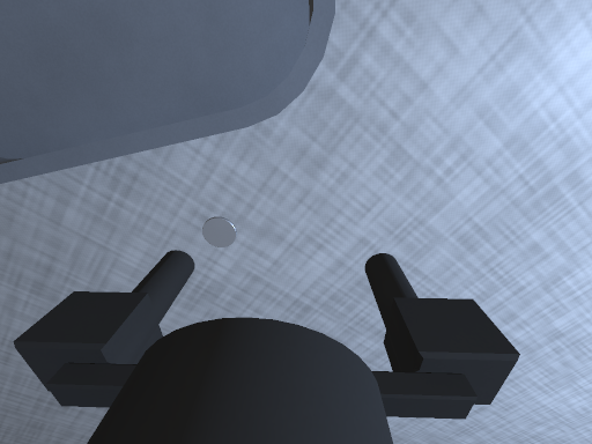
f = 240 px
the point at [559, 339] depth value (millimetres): 198
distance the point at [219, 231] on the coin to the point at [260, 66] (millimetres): 90
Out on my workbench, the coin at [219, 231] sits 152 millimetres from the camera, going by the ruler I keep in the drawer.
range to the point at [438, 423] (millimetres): 260
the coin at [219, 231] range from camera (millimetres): 152
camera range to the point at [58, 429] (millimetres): 249
